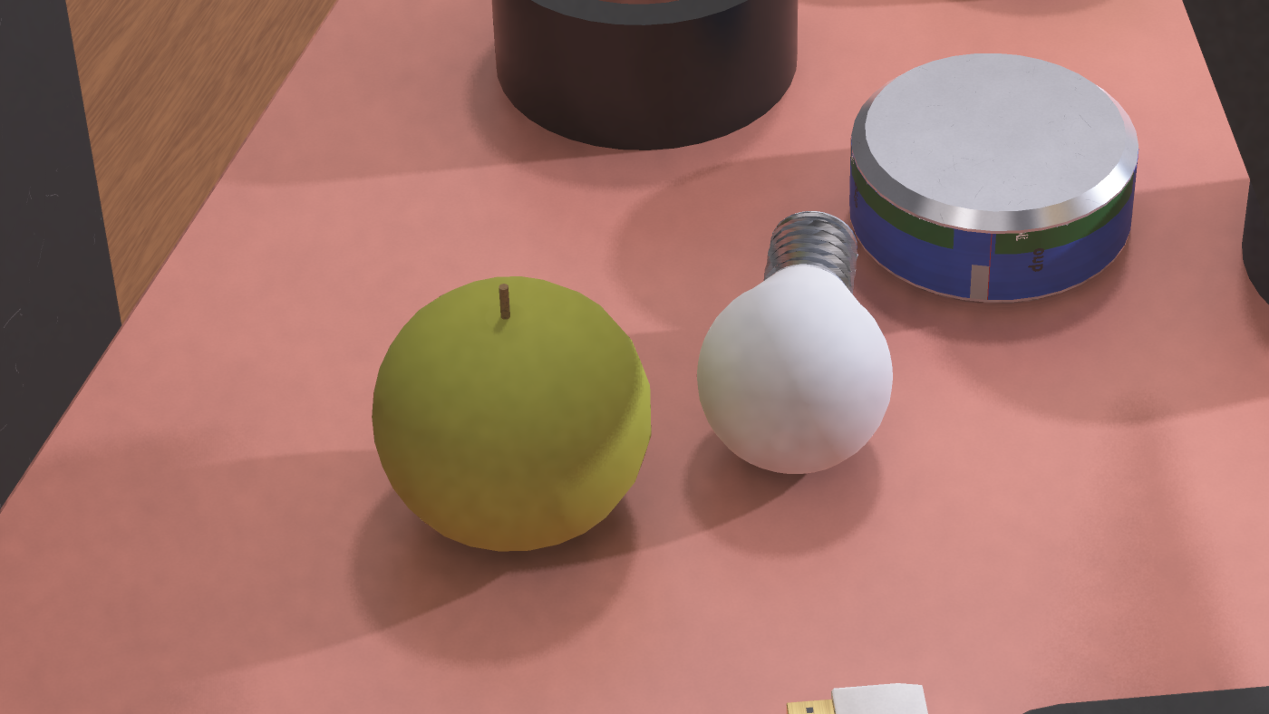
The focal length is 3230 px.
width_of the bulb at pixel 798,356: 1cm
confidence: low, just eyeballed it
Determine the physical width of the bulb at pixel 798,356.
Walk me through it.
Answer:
Depth ≈ 87.8 cm
Opposite edges: (732, 300), (888, 403)
Size in pixels = sqrt((888 - 732)^2 + (403 - 300)^2) = 187 px
Real size = depth * size in pixels / focal length = 87.8 * 187 / 3230 = 5.1 cm
